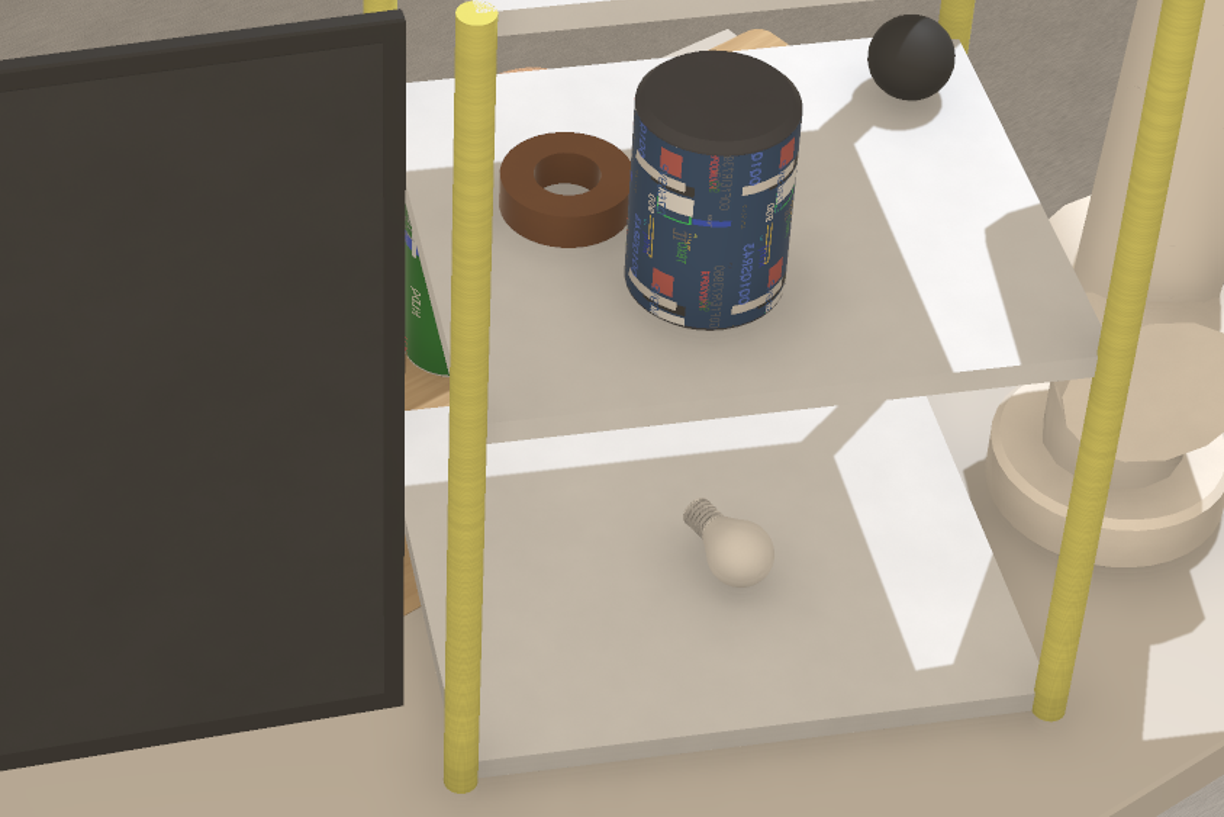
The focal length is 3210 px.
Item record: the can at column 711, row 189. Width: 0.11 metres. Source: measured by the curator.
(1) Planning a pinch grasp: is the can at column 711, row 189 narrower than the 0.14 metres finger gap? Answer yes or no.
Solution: yes
